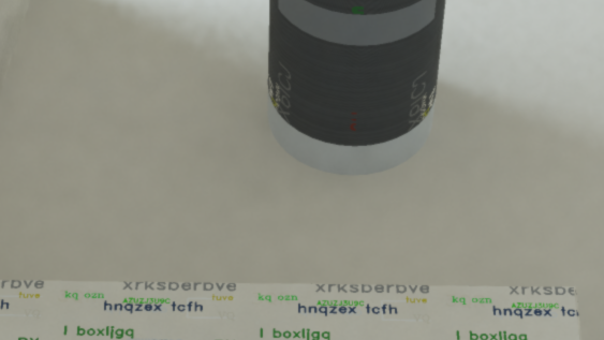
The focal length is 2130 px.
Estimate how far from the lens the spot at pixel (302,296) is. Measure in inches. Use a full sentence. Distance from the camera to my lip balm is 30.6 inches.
The spot at pixel (302,296) is at a depth of 25.9 inches.
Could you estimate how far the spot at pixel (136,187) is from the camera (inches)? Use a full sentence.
The camera is separated from the spot at pixel (136,187) by 28.9 inches.
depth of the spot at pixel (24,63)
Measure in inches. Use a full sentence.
In camera coordinates, the spot at pixel (24,63) has a depth of 30.4 inches.
